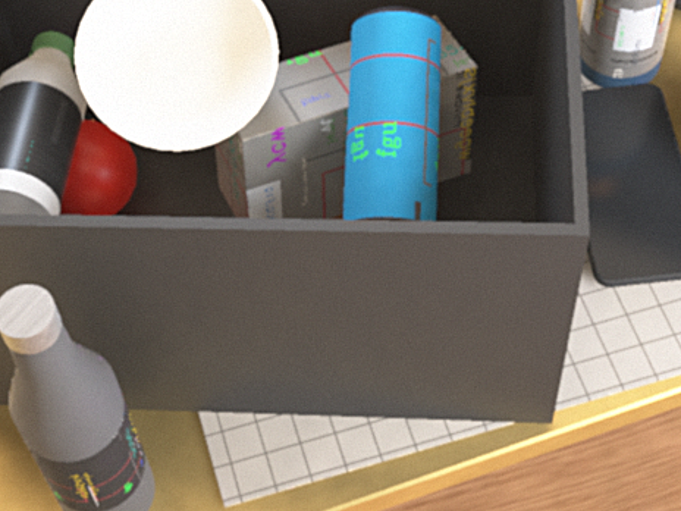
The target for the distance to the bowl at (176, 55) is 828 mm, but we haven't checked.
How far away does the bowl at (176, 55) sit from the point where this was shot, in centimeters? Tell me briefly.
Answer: Around 85.6 cm.
